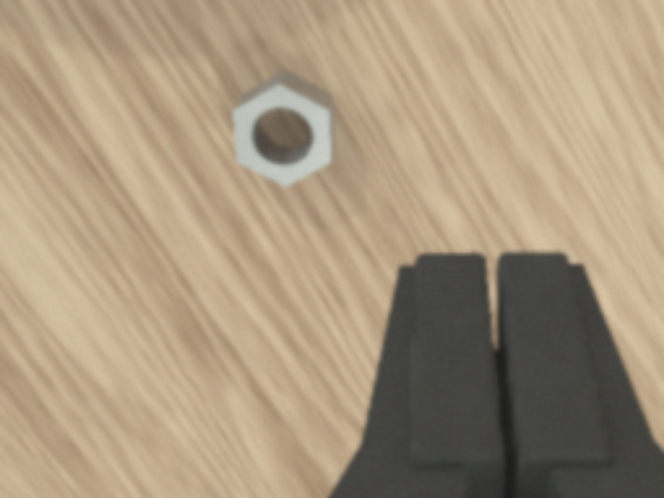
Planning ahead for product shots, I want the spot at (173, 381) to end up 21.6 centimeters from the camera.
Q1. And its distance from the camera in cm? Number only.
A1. 26.4

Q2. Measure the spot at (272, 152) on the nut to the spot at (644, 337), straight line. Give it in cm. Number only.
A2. 9.6

